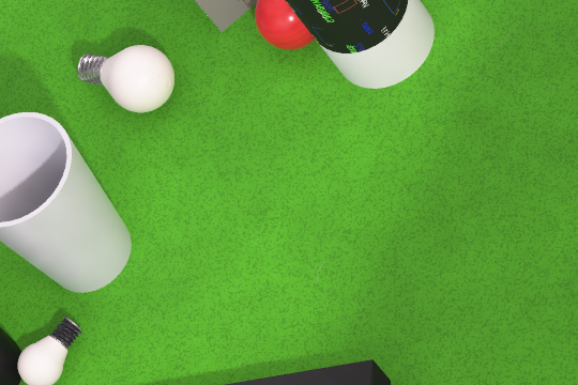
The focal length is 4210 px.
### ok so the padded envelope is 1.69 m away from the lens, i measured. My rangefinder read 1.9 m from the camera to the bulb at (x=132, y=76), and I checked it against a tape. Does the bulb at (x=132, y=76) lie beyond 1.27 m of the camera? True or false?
true

